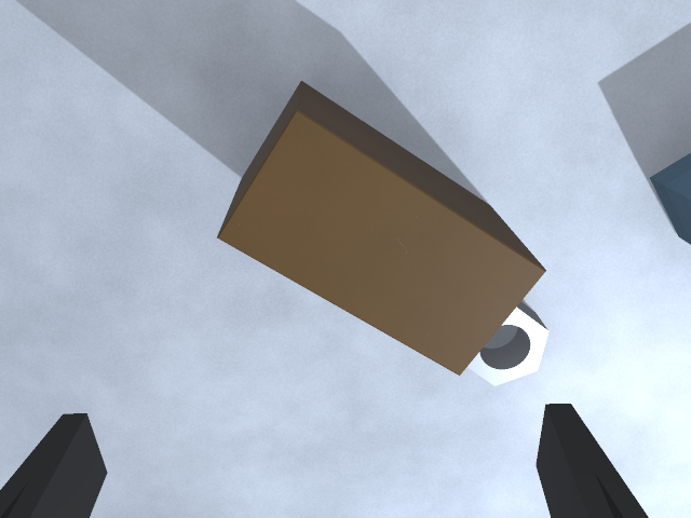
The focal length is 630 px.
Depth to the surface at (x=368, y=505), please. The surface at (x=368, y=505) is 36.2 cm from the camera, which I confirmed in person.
36.2 cm
